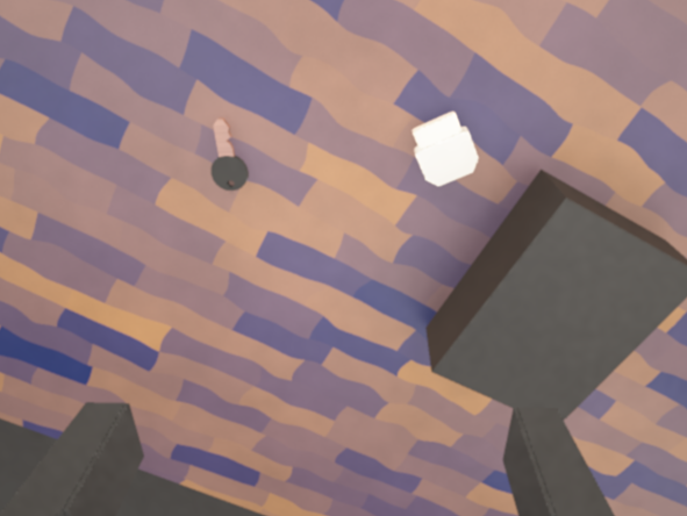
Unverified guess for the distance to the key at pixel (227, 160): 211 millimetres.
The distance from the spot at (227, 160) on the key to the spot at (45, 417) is 244 millimetres.
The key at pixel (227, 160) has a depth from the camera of 264 millimetres.
